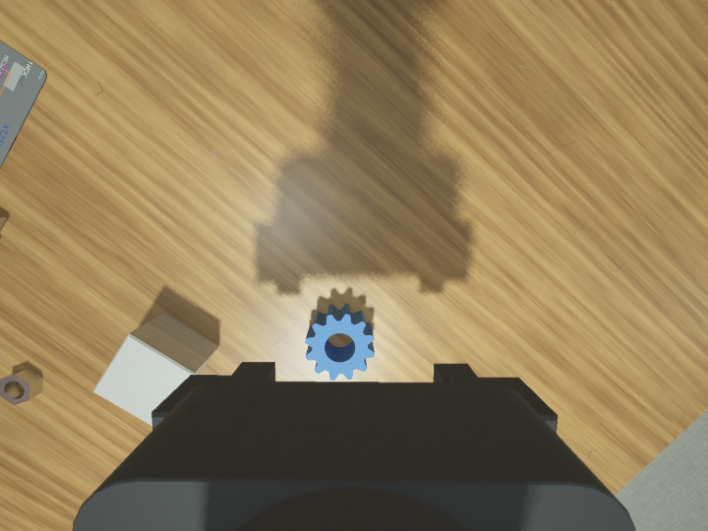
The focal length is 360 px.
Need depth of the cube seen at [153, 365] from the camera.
Close to 16.6 cm.
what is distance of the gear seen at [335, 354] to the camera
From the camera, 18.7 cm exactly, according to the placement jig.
Using the given value, 18.7 cm.
